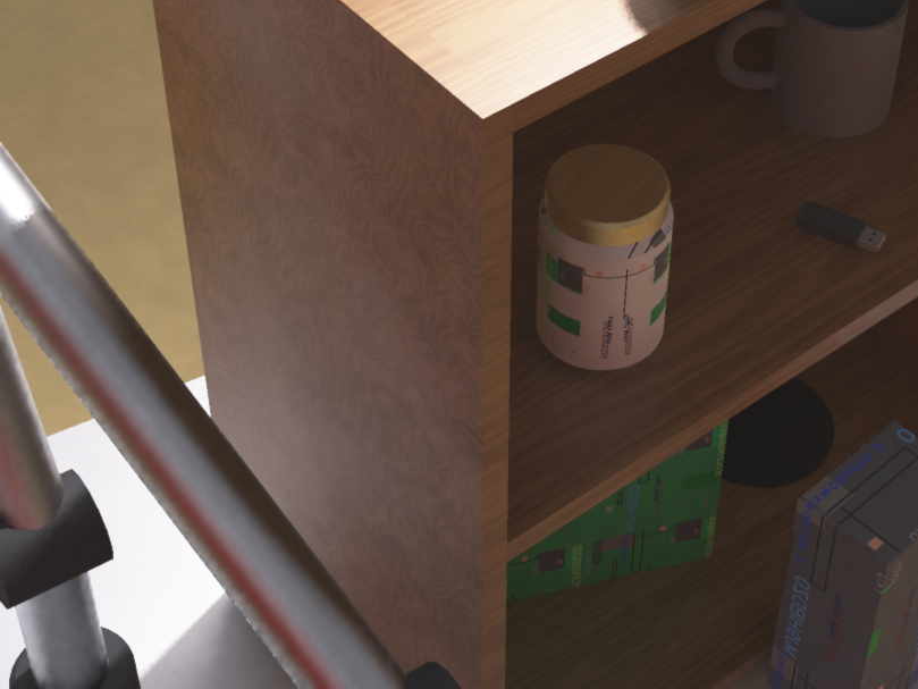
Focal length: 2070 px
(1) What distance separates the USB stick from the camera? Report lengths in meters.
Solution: 1.1 m
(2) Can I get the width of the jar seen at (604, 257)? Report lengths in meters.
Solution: 0.063 m
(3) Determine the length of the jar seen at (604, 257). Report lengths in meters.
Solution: 0.113 m
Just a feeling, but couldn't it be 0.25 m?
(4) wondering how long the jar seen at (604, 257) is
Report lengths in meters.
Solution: 0.113 m
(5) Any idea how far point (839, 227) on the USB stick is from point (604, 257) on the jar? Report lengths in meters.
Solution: 0.181 m
